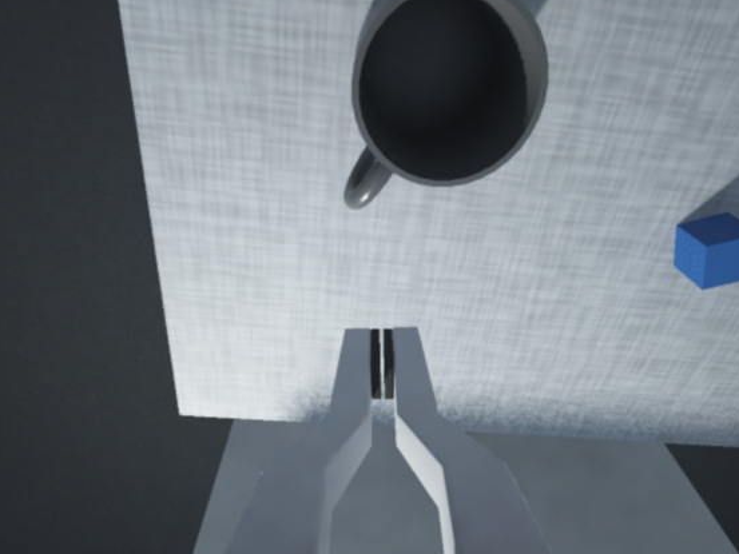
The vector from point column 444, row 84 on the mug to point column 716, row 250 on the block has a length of 20 centimeters.
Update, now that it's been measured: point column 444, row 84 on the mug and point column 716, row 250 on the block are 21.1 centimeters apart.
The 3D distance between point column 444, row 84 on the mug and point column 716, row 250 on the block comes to 21.1 centimeters.
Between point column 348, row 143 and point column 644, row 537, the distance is 67.8 centimeters.
